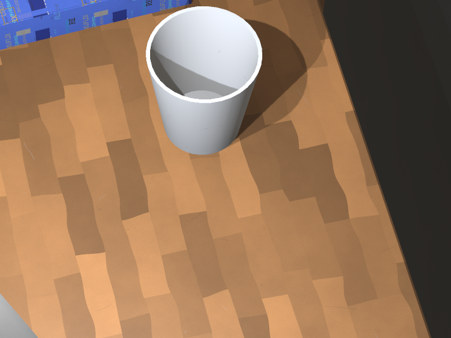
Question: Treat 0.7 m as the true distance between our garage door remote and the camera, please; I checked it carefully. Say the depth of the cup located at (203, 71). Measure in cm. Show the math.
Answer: True size ≈ 8.3 cm
Edges: (146, 61), (250, 95)
Size in pixels = √((250 - 146)² + (95 - 61)²) = 109 px
Focal length ≈ 1710 px
Distance from the camera = focal length × true size / size in pixels = 1710 × 8.3 / 109 = 130.2 cm
